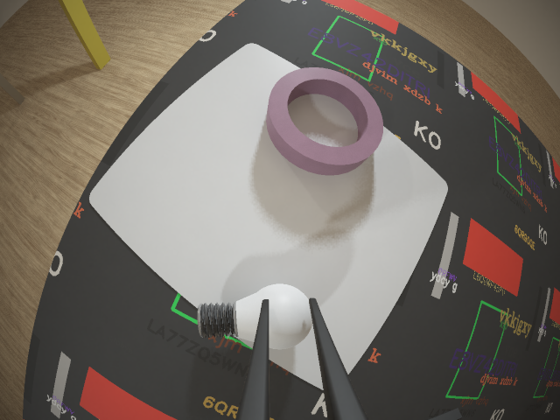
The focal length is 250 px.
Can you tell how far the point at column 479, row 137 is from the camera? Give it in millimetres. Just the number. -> 270
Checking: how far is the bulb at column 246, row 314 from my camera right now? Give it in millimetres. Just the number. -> 149
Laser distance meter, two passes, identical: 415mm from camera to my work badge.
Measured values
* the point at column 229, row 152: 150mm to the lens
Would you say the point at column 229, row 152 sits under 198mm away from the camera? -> yes
